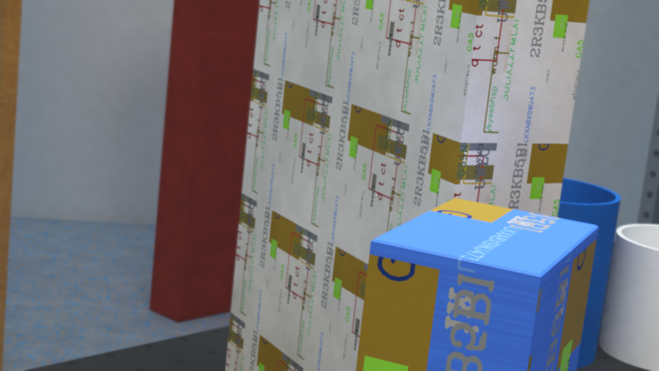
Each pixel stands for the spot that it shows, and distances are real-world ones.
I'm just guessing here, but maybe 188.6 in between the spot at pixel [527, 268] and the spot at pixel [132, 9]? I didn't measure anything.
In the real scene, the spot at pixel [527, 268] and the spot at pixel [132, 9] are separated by 138.8 in, point to point.
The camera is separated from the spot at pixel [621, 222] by 169.5 in.
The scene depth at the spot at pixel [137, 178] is 155.4 in.
